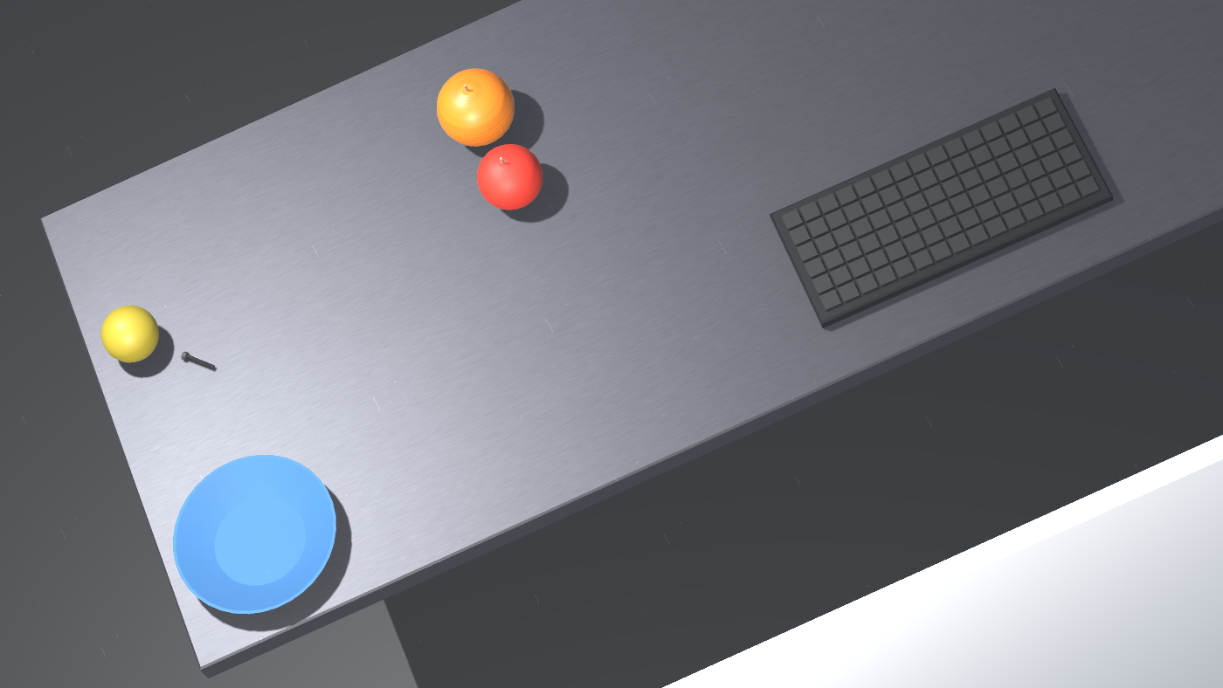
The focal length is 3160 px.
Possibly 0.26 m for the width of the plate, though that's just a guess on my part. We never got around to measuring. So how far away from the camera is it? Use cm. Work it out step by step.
Real span ≈ 16.0 cm
Edge pixels: (194, 594), (314, 474)
Apparent span = √((314 - 194)² + (594 - 474)²) = 170 px
Distance = focal length · real span / apparent span = 3160 · 16.0 / 170 = 297.4 cm
